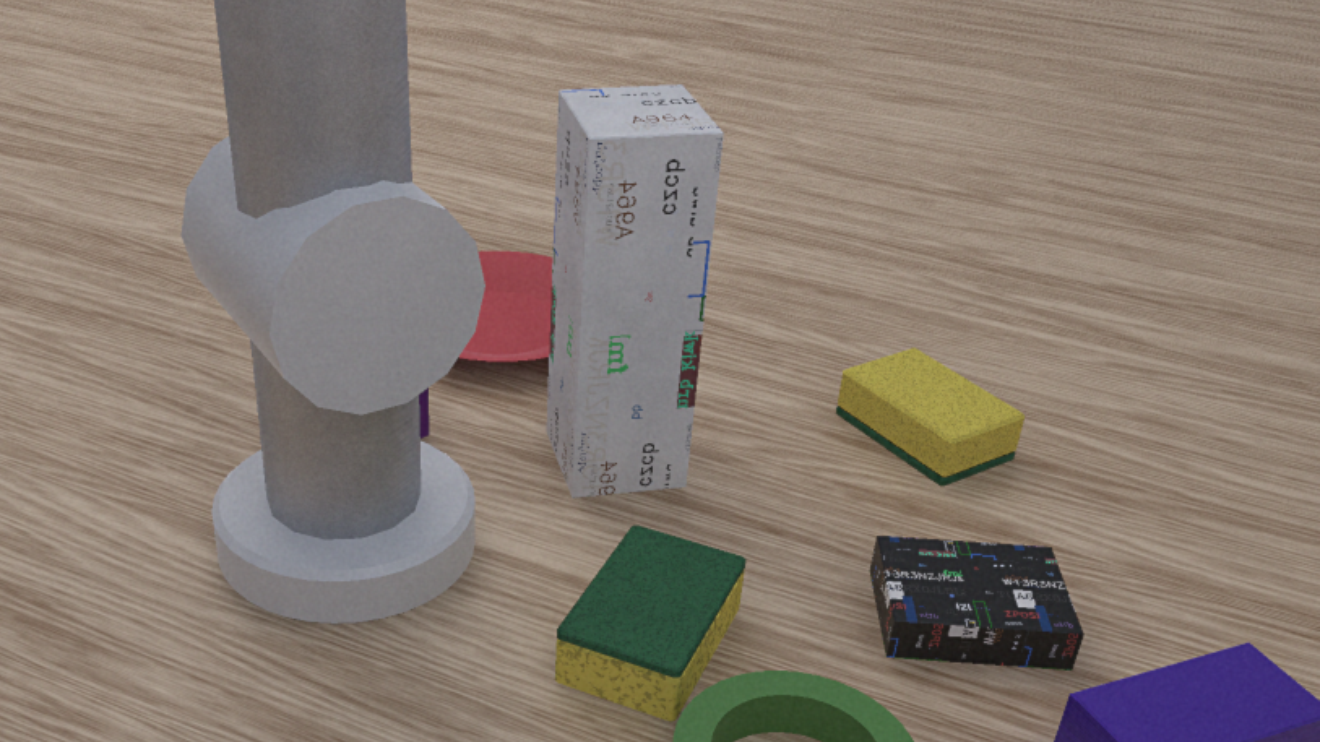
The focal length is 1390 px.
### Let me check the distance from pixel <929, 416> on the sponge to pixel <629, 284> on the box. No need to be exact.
It comes to 22 cm.

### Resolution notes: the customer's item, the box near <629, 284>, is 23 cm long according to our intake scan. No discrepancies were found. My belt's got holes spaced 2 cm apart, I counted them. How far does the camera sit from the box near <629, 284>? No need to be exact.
The camera is 75 cm from the box near <629, 284>.

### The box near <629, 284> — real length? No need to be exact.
It's 23 cm long.

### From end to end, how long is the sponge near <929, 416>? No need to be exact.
11 cm end to end.

